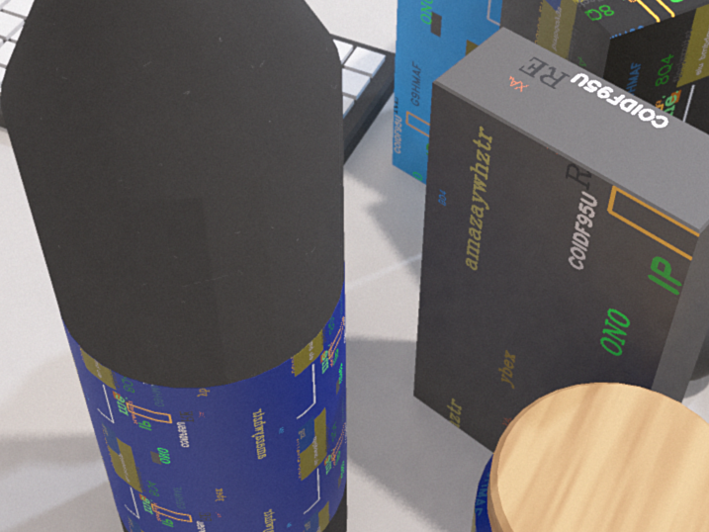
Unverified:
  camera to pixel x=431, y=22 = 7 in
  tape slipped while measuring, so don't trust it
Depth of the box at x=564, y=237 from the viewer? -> It's about 15.9 in away.
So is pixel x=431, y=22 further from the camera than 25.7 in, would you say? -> No.
